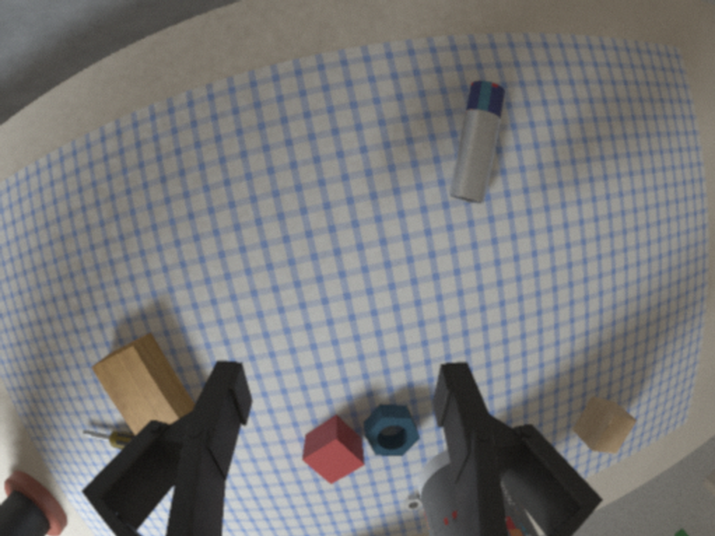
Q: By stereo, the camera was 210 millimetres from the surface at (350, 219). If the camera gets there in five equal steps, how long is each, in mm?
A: 42 millimetres.
